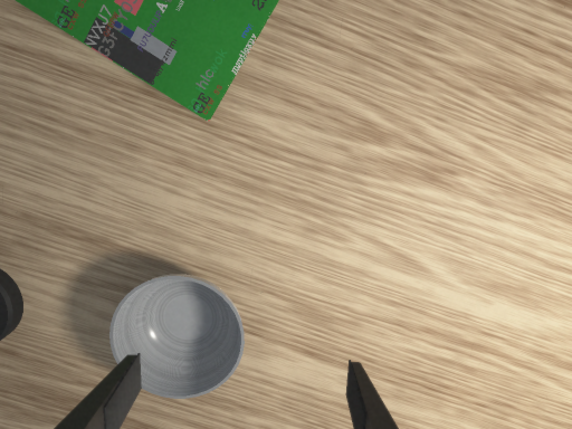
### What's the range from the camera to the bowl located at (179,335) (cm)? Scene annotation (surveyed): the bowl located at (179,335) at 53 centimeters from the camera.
53 centimeters

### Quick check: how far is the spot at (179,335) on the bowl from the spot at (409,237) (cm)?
~33.7 centimeters

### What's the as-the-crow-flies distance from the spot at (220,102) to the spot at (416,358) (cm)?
~43.8 centimeters

